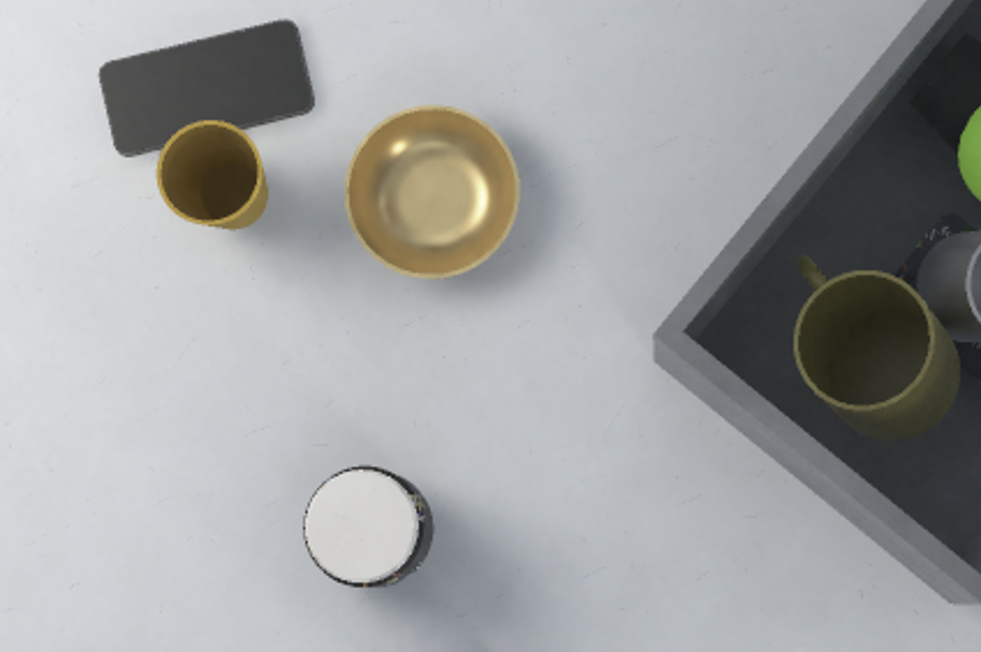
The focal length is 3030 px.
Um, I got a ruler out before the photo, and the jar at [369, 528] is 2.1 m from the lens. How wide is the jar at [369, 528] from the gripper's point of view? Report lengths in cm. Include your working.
Distance from the camera = 210.0 cm, as given
Edge pixels: (304, 527), (431, 527)
Size in pixels = 431 − 304 = 127 px
Real size = distance from the camera × size in pixels / focal length = 210.0 × 127 / 3030 = 8.8 cm
